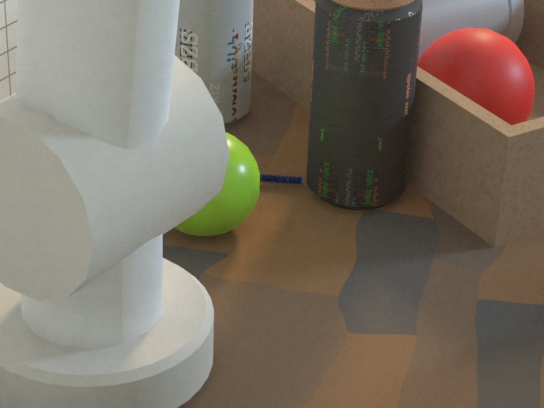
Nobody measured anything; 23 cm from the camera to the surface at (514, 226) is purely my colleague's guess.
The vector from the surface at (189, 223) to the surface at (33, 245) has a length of 18.9 cm.
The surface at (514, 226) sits 87.8 cm from the camera.
